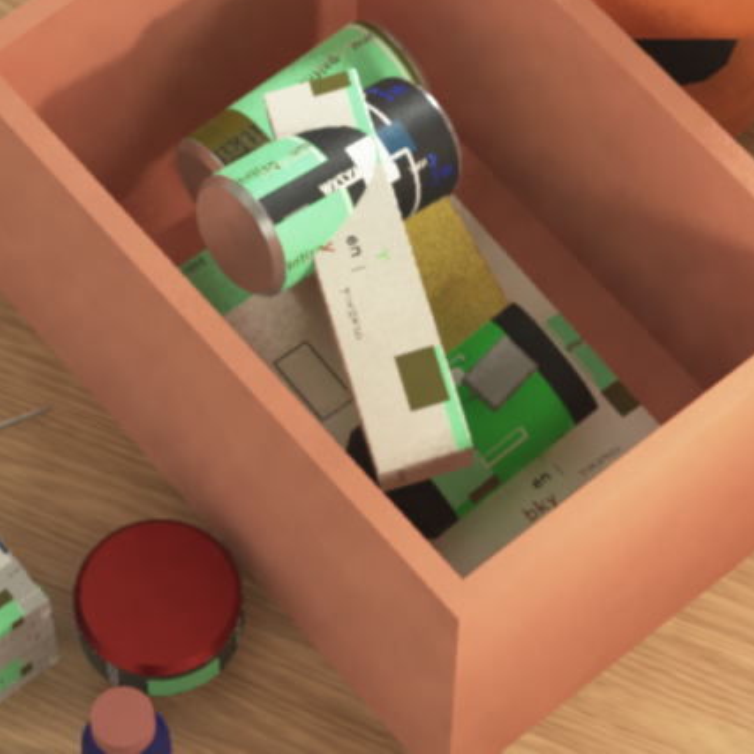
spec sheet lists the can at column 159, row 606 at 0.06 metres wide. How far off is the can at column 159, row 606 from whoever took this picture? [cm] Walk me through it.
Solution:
Real size = 6.0 cm (your figure)
Edges: (75, 607), (242, 607)
Apparent size = 242 - 75 = 167 px
Focal length ≈ 3800 px
Depth = focal length * real size / apparent size = 3800 * 6.0 / 167 = 136.5 cm
